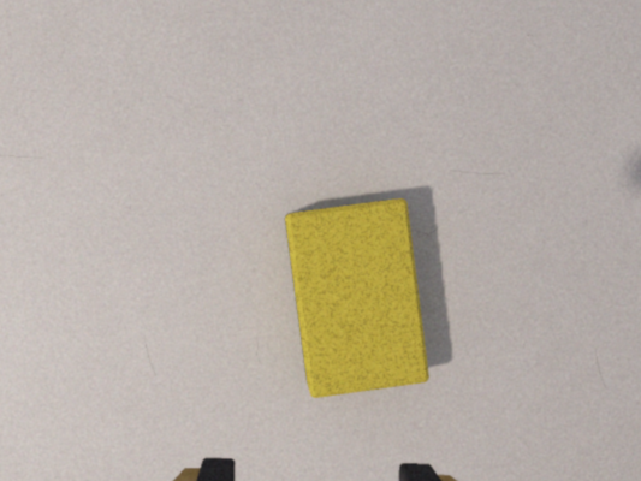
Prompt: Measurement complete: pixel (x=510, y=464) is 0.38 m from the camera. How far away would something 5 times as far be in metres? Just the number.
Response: 1.9

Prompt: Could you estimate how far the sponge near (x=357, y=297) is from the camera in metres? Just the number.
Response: 0.342

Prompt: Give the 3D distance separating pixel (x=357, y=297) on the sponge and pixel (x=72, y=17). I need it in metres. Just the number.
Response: 0.204

